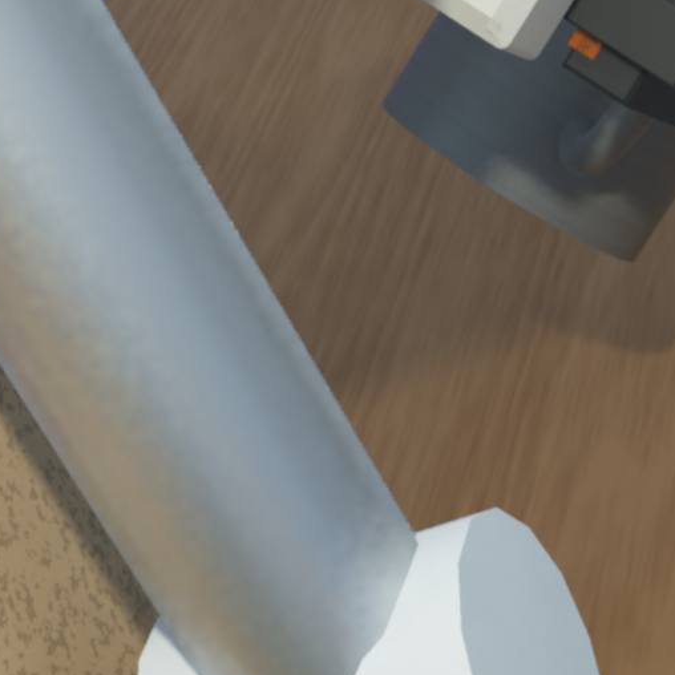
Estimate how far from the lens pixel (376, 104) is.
122.1 centimetres, roughly.
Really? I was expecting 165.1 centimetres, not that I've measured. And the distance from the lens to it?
About 122.1 centimetres.
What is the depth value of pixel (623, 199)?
Roughly 73.4 centimetres.
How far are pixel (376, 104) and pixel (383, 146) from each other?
Straight line: 5.4 centimetres.
